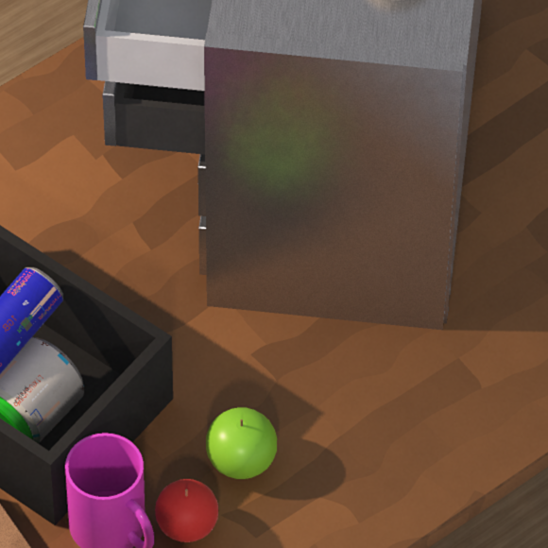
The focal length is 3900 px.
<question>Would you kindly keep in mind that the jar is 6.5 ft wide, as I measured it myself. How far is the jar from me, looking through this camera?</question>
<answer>around 13.4 ft</answer>
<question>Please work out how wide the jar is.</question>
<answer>I think there's been a mix-up: it looks like 0.3 ft, not 6.5 ft.</answer>
